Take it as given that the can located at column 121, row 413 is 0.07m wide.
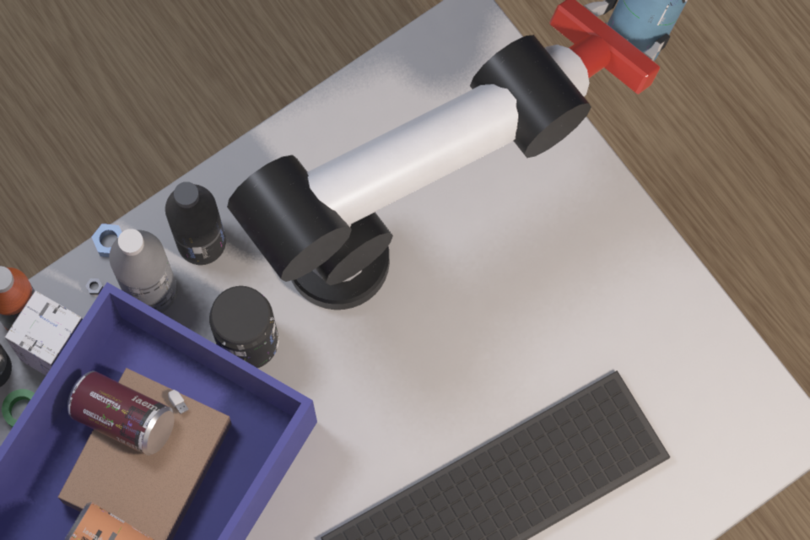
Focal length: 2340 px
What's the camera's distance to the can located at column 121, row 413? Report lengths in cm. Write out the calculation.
Actual size = 7.0 cm (your figure)
Opposite edges: (108, 436), (132, 389)
Size in pixels = √((132 − 108)² + (436 − 389)²) = 53 px
Depth = focal length × actual size ÷ size in pixels = 2340 × 7.0 ÷ 53 = 309.1 cm
